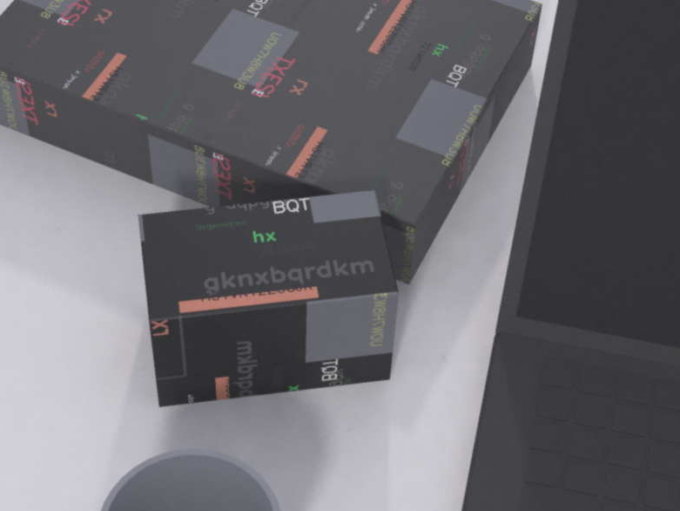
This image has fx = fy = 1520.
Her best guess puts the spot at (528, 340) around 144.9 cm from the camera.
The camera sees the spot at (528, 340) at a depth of 77.8 cm.
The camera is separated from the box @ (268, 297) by 71.1 cm.
